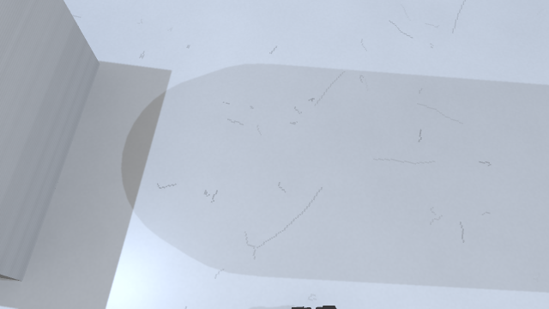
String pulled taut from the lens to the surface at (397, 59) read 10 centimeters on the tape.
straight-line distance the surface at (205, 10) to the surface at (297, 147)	4 centimeters
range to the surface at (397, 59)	10 centimeters
